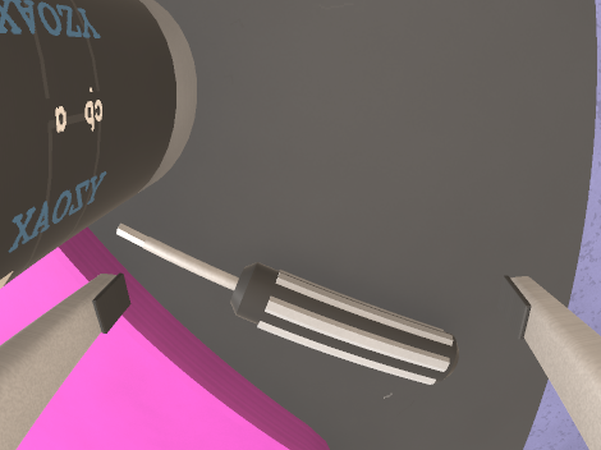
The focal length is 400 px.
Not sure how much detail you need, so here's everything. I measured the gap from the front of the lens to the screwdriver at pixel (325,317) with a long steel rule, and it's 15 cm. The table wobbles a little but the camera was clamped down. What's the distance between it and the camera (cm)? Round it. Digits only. 15
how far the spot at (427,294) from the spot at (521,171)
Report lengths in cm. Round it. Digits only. 7
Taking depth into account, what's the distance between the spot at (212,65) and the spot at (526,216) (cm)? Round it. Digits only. 14
